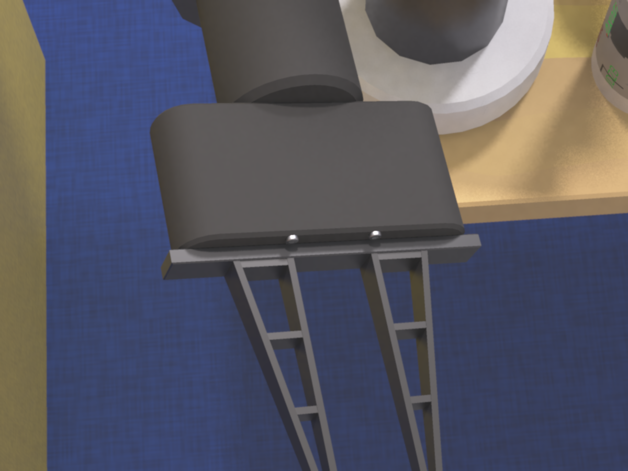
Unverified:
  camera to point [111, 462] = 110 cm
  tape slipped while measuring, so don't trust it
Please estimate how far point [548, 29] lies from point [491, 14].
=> 5.5 cm
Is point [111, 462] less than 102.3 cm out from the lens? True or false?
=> false
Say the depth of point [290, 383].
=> 157.3 cm
